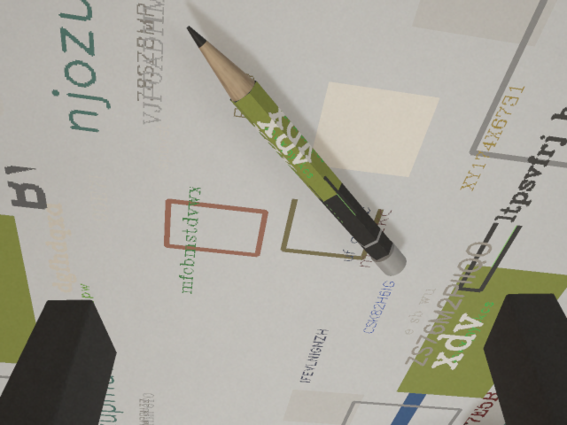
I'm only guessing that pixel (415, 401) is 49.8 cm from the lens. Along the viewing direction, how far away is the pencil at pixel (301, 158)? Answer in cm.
Approximately 15.7 cm.

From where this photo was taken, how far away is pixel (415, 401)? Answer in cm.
Approximately 26.3 cm.

